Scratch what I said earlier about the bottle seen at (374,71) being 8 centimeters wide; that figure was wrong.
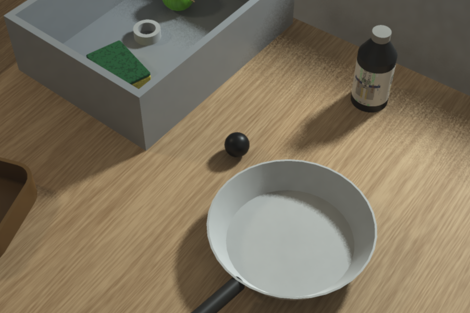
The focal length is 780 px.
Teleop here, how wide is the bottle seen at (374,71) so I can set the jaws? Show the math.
Distance from the camera ≈ 124.7 cm
Endpoints: (355, 64), (393, 72)
Apparent size = sqrt((393 - 355)^2 + (72 - 64)^2) = 39 px
Real size = distance from the camera * apparent size / focal length = 124.7 * 39 / 780 = 6.2 cm
